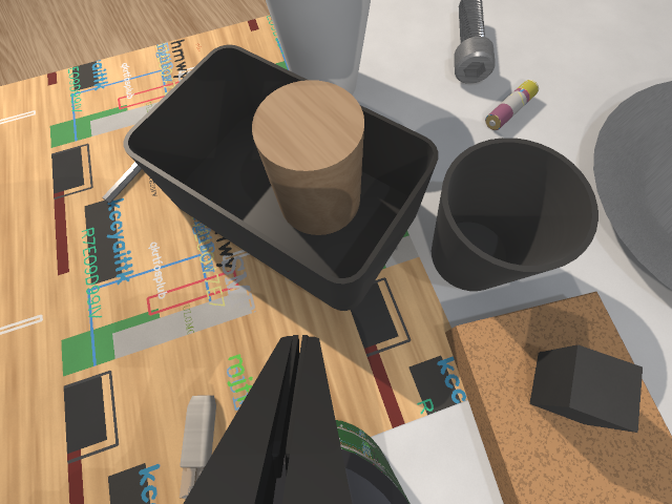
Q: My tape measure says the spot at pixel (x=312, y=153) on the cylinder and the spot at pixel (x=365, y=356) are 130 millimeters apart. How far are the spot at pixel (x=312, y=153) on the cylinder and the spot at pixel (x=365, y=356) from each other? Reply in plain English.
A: Straight line: 130 millimeters.
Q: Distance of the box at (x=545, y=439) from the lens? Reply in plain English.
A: The depth is 185 millimeters.
